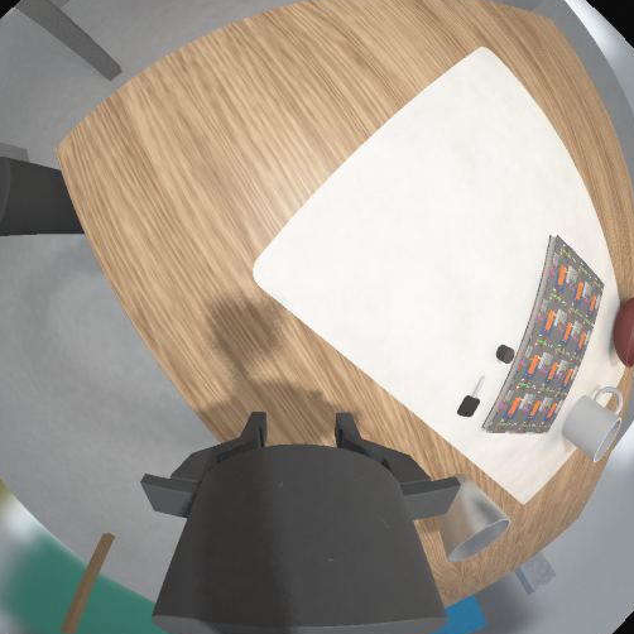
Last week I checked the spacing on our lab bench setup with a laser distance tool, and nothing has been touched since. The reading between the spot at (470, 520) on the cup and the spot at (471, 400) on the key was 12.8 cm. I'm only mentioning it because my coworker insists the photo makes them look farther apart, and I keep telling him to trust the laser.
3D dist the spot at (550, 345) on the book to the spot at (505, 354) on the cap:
8 cm
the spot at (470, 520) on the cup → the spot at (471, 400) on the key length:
12.8 cm
